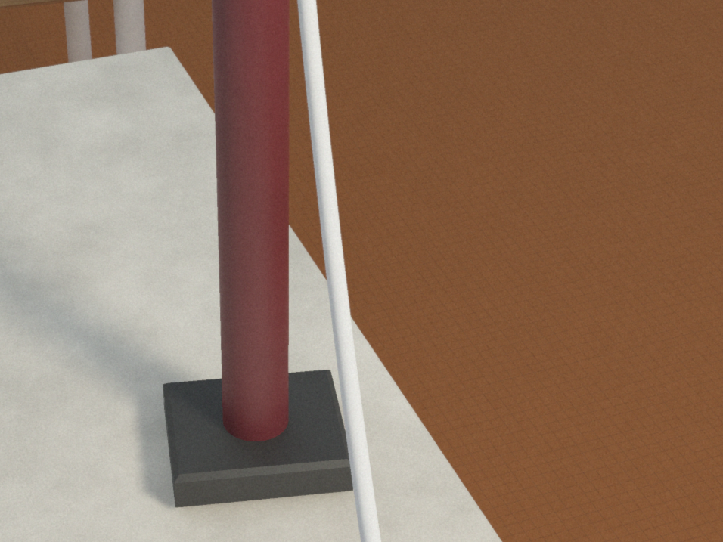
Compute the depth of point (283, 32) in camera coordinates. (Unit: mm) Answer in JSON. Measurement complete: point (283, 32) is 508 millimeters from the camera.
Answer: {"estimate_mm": 508}
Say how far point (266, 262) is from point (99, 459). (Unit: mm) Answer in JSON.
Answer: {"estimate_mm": 108}
